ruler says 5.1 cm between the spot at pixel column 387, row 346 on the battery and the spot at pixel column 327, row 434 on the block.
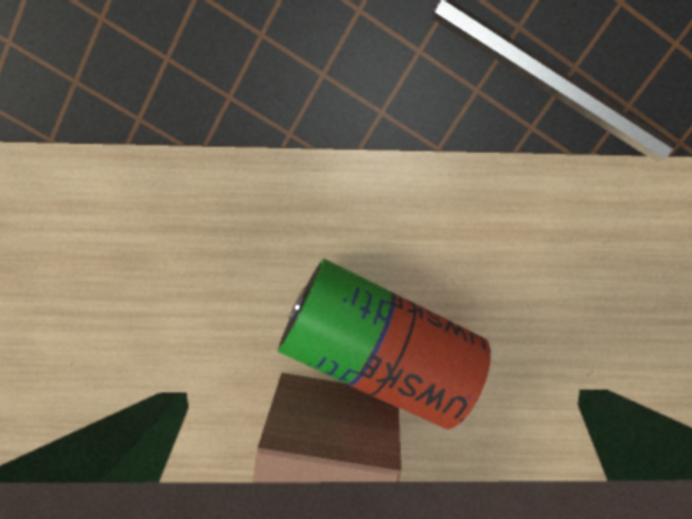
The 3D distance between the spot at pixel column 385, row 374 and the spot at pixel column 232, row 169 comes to 11.3 cm.
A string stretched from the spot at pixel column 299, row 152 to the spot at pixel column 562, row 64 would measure 11.9 cm.
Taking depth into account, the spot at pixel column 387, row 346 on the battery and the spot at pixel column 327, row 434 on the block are 5.1 cm apart.
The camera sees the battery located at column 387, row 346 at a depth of 23 cm.
